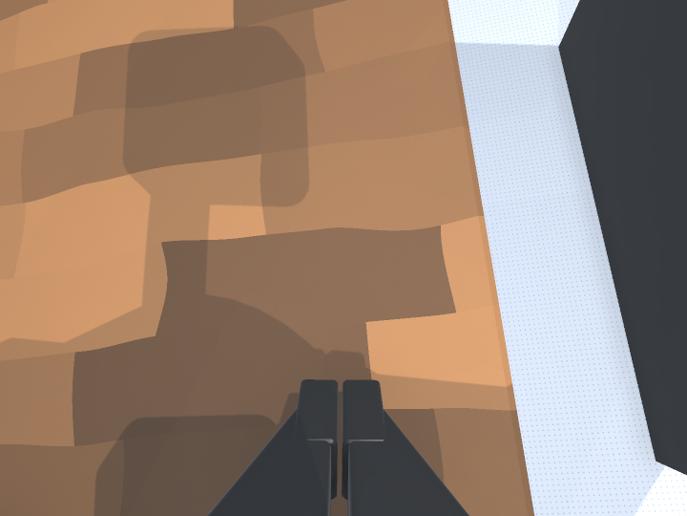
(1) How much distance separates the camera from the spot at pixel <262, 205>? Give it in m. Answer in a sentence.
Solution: The spot at pixel <262, 205> sits 0.132 meters from the camera.
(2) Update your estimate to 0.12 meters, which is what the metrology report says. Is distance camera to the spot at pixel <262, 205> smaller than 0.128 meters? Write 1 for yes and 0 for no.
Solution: 1
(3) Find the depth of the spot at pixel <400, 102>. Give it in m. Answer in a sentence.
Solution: The distance between the lens and the spot at pixel <400, 102> is 0.12 meters.
